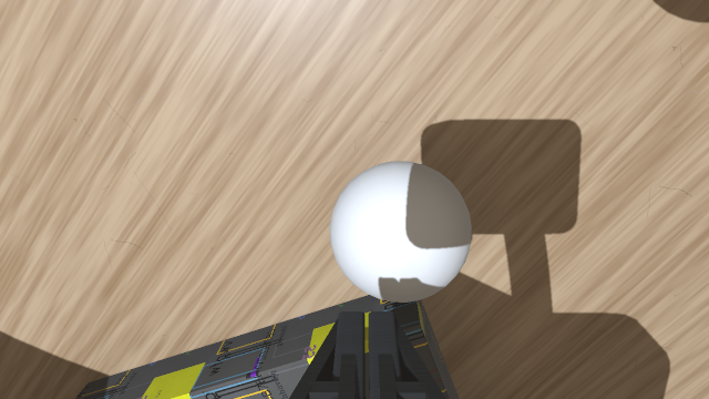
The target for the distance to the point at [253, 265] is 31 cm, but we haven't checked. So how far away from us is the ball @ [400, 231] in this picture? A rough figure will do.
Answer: 16 cm
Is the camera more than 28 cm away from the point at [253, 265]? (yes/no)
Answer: no
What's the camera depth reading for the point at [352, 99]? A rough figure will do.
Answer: 20 cm
